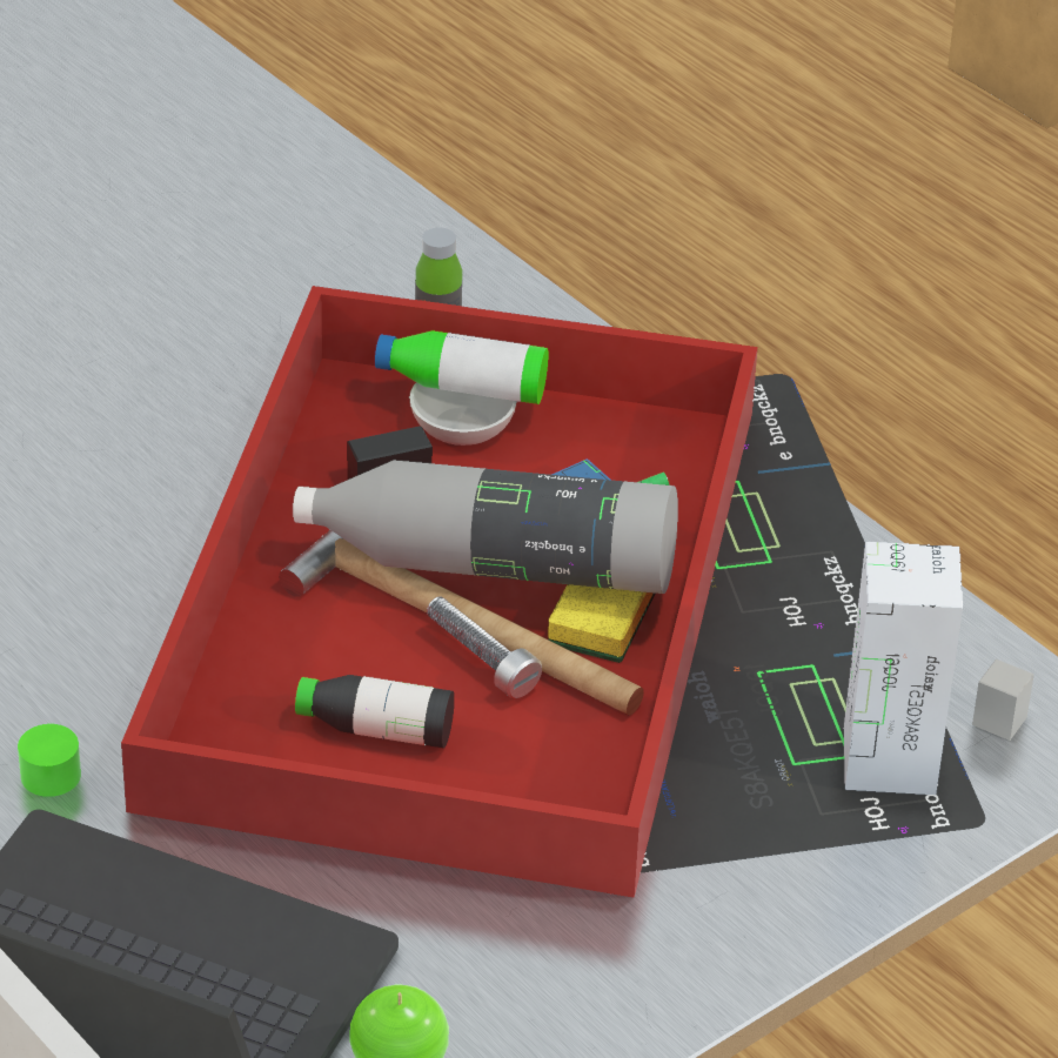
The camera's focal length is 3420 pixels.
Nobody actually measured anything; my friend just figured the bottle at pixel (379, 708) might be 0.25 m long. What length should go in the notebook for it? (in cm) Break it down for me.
Depth ≈ 268.8 cm
Opposite edges: (296, 695), (451, 720)
Apparent size = √((451 - 296)² + (720 - 695)²) = 157 px
Physical size = depth × apparent size / focal length = 268.8 × 157 / 3420 = 12.3 cm
